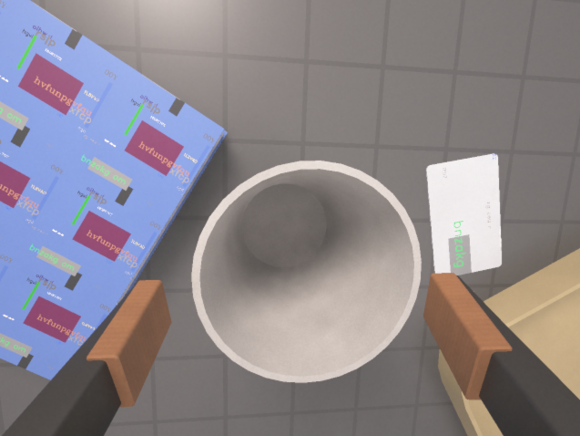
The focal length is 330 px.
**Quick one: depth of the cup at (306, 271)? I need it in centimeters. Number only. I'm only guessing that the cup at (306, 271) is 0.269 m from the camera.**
22

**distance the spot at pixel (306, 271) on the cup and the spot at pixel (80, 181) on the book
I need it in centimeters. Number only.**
14.1

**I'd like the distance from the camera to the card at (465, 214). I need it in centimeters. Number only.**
24.4

